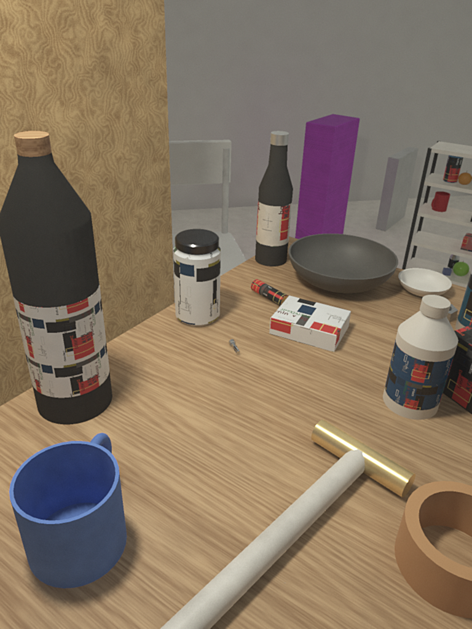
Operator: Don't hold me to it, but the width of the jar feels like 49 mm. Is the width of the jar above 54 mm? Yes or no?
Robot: Yes.
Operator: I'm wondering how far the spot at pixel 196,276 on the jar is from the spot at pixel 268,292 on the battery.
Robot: 156 mm.
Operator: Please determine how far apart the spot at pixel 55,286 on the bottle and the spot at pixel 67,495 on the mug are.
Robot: 198 mm.
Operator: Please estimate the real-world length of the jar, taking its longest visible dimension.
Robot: 140 mm.
